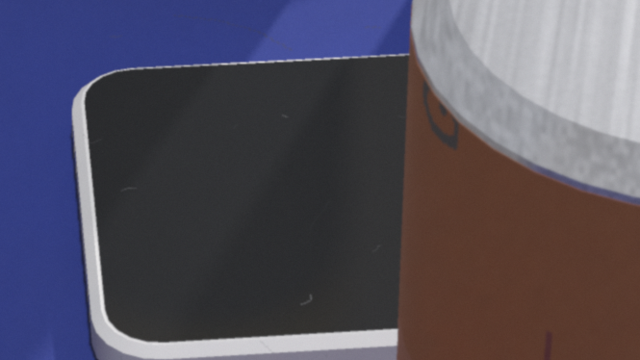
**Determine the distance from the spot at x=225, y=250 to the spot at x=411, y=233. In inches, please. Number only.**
5.3

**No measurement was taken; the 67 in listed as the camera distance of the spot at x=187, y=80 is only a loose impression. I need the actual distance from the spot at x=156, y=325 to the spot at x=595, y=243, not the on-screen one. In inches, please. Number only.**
6.2

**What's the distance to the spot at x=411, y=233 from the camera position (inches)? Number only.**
15.7

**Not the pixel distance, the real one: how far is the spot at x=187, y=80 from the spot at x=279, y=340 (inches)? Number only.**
2.6

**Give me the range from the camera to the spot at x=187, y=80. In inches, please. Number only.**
22.3

